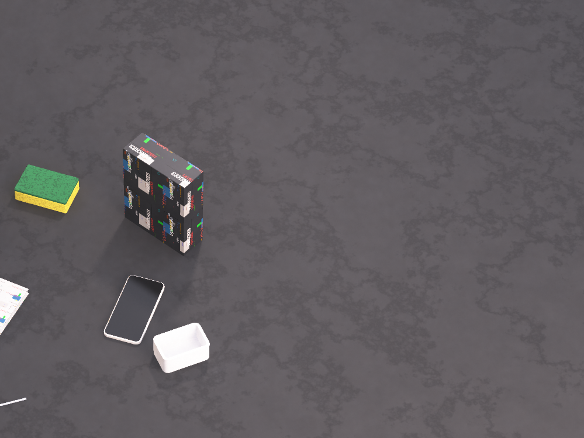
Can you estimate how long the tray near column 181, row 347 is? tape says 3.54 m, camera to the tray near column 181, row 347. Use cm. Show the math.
Distance = 354.0 cm (from the question)
Opposite edges: (155, 356), (207, 338)
Size in the image = √((207 − 155)² + (356 − 338)²) = 55 px
Focal length ≈ 1950 px
Physical size = distance × size in the image / focal length = 354.0 × 55 / 1950 = 10.0 cm
